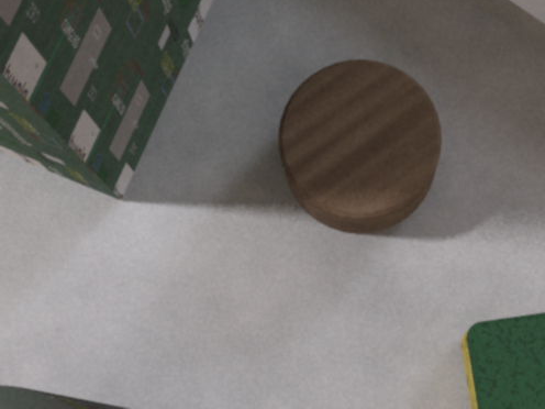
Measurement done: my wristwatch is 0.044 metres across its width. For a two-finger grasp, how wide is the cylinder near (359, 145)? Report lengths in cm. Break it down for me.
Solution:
Depth ≈ 31.4 cm
Opposite edges: (283, 163), (439, 128)
Apparent span = √((439 − 283)² + (163 − 128)²) = 160 px
Focal length ≈ 1280 px
True span = depth × apparent span / focal length = 31.4 × 160 / 1280 = 3.9 cm
